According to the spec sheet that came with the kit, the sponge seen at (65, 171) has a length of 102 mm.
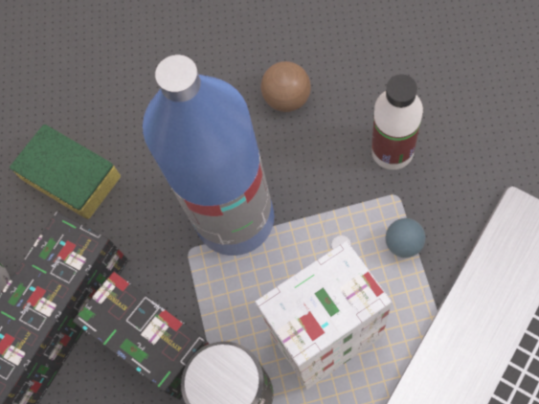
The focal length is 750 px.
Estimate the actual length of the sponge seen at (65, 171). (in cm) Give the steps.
Actual size = 10.2 cm (your figure)
So the length is 10.2 cm.
